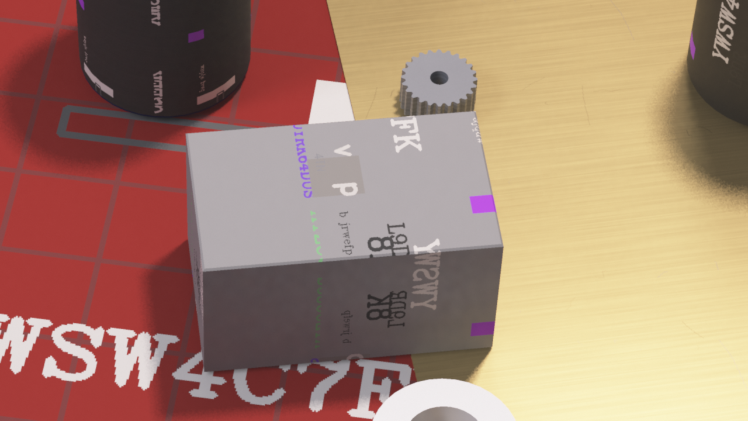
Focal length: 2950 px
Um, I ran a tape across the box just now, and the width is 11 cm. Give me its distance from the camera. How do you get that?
True size = 11.0 cm (given)
Edge pixels: (190, 253), (499, 226)
Size in the image = sqrt((499 - 190)^2 + (253 - 226)^2) = 310 px
Depth = focal length * true size / size in the image = 2950 * 11.0 / 310 = 104.7 cm
